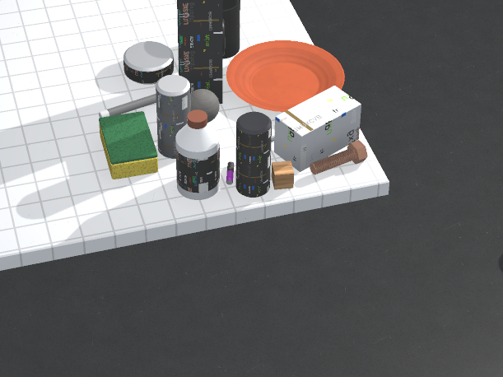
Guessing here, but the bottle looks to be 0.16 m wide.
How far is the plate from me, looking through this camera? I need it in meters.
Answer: 2.37 m.
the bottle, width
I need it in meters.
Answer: 0.06 m.
